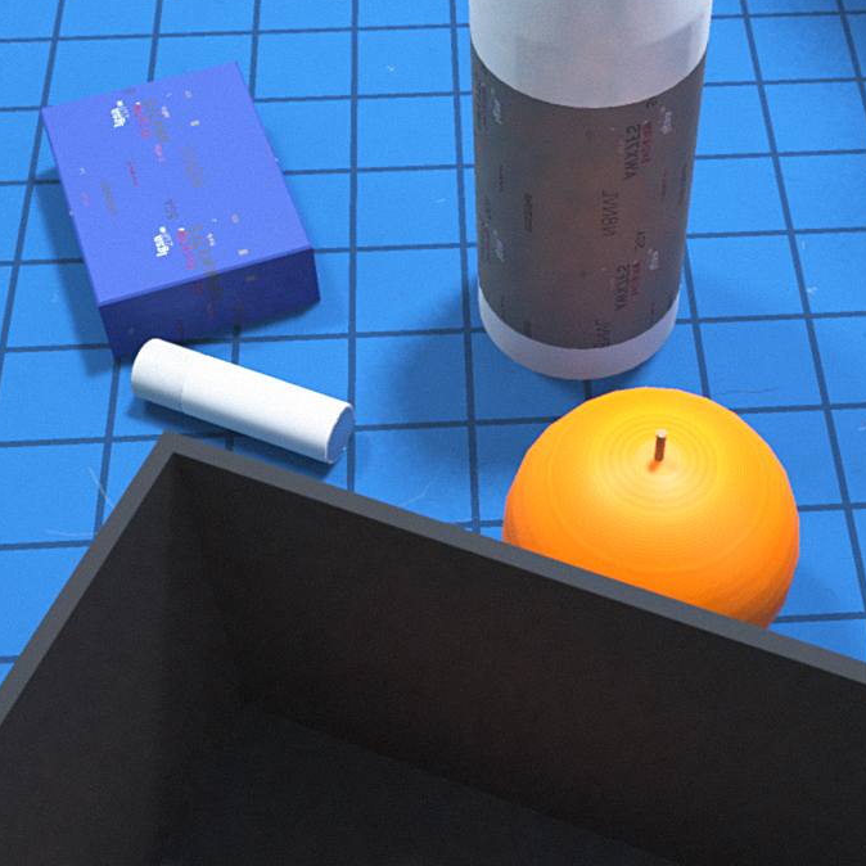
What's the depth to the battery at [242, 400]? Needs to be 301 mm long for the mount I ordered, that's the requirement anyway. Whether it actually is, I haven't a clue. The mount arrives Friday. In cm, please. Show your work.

Actual size ≈ 6.7 cm
Edge pixels: (134, 364), (348, 436)
Size in the image = √((348 - 134)² + (436 - 364)²) = 226 px
Focal length ≈ 1680 px
Distance from the camera = focal length × actual size / size in the image = 1680 × 6.7 / 226 = 49.8 cm
